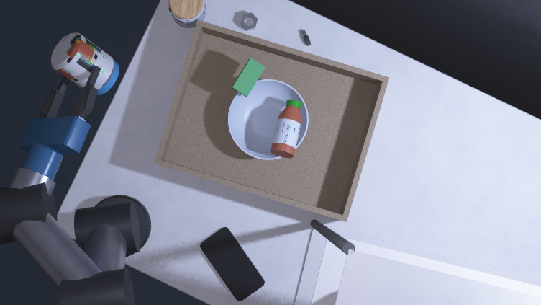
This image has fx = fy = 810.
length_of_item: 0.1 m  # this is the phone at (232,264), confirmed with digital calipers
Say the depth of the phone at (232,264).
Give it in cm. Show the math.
Physical size ≈ 10.0 cm (your figure)
Edges: (212, 235), (252, 292)
Size in pixels = sqrt((252 - 212)^2 + (292 - 235)^2) = 70 px
Distance from the camera = focal length * physical size / size in pixels = 810 * 10.0 / 70 = 115.7 cm
